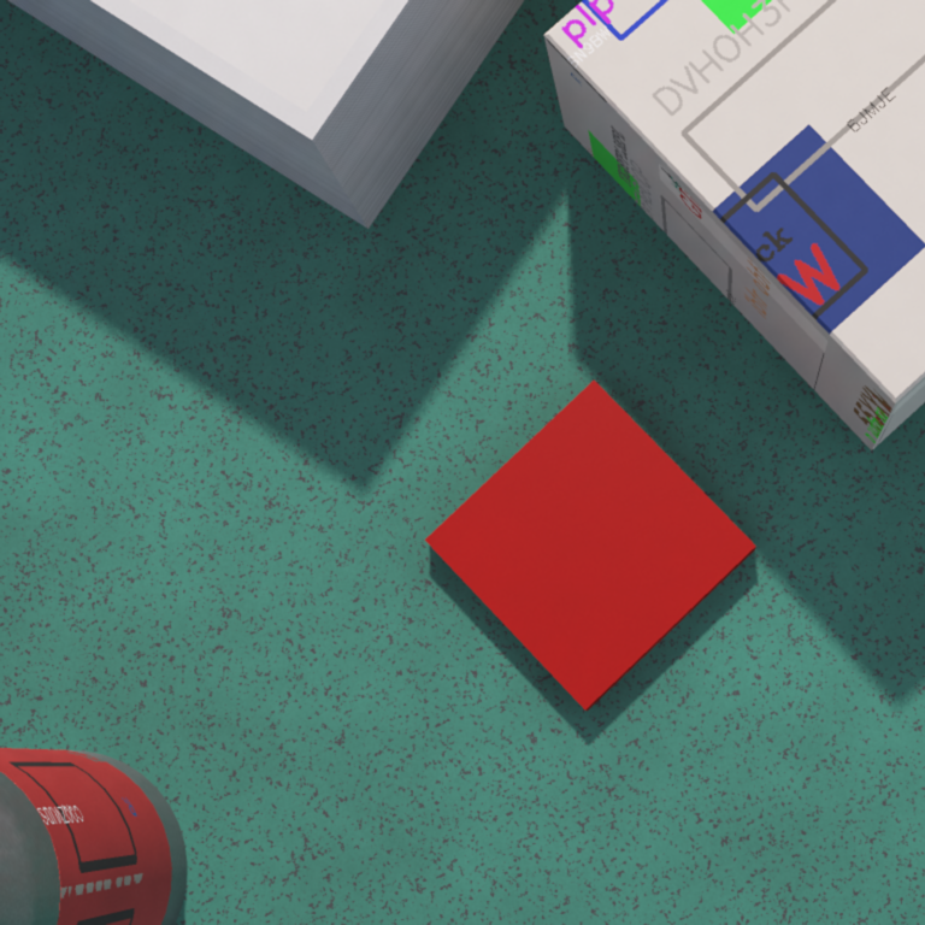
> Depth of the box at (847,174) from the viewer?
45.1 centimetres
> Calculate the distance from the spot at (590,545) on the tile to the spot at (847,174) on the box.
11.5 centimetres
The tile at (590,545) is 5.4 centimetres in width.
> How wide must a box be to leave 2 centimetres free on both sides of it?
9.4 centimetres
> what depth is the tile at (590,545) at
46.1 centimetres
